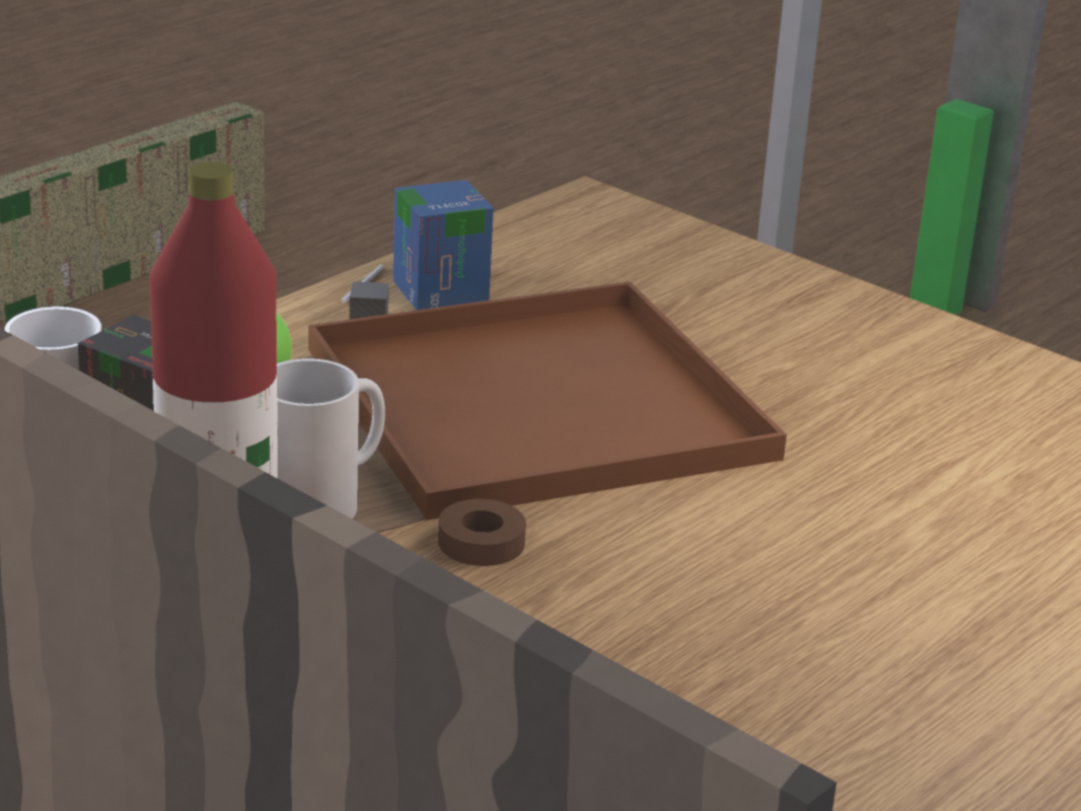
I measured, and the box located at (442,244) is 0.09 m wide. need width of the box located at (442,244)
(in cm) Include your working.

Physical span: about 9.0 cm (as stated)
There's nothing to calculate: the width is 9.0 cm.
